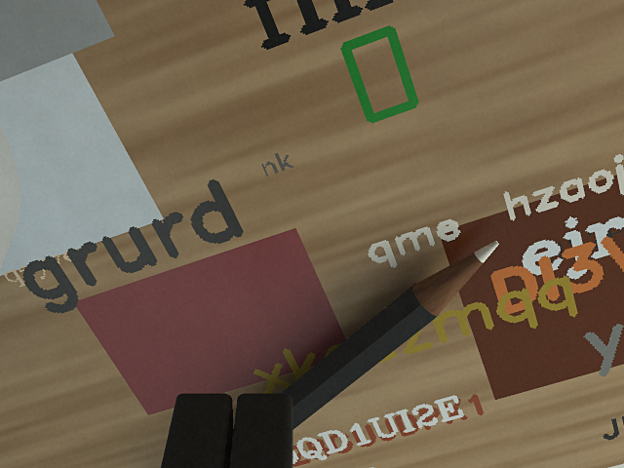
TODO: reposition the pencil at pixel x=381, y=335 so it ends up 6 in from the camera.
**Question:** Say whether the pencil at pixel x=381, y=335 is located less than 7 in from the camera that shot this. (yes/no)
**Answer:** yes

